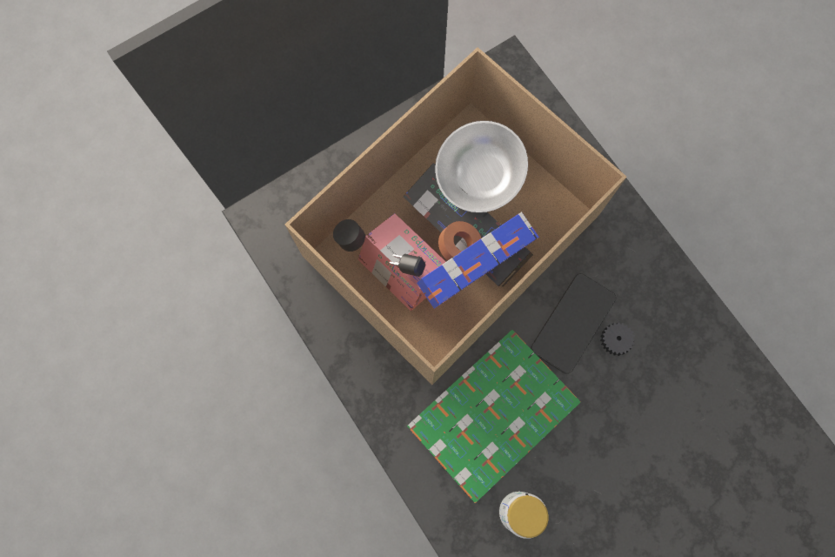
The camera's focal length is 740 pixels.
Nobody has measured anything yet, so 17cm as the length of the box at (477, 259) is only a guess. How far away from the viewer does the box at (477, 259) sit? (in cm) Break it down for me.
True span ≈ 19.0 cm
Opposite edges: (425, 294), (529, 225)
Span in the image = √((529 - 425)² + (294 - 225)²) = 125 px
Distance = focal length × true span / span in the image = 740 × 19.0 / 125 = 112.5 cm
